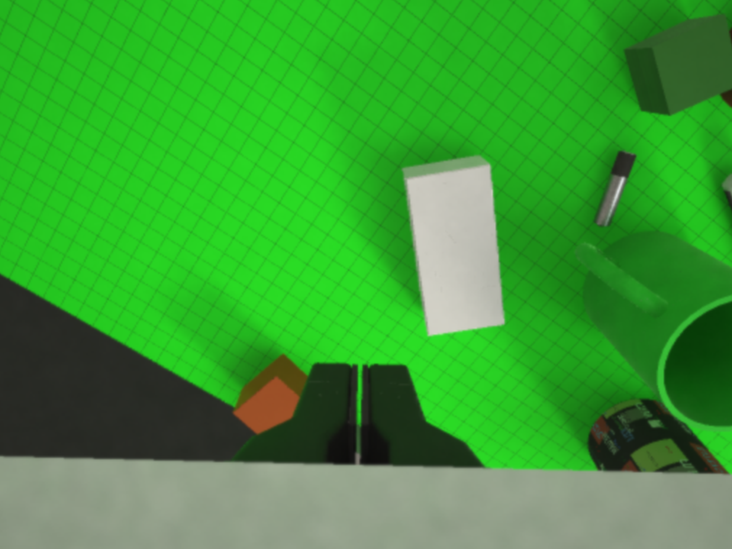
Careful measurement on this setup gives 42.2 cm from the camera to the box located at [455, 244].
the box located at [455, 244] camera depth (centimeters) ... 42.2
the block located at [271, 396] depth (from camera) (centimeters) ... 47
